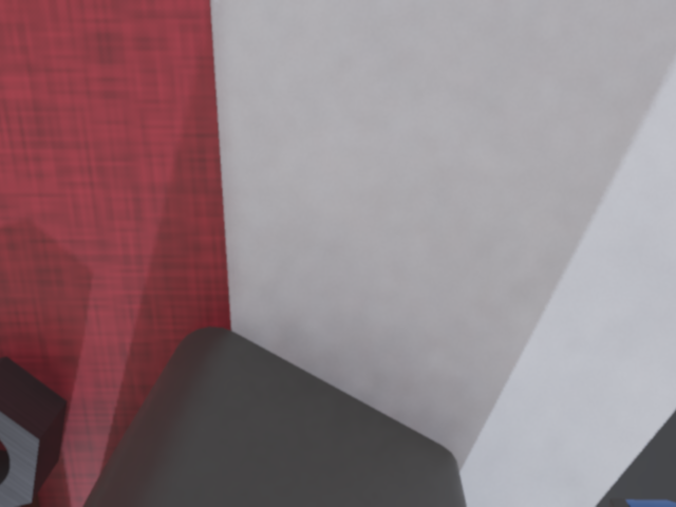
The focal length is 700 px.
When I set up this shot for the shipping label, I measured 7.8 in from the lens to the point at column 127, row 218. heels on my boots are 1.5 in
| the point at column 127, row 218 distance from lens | 7.8 in |
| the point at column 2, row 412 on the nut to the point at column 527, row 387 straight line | 6 in |
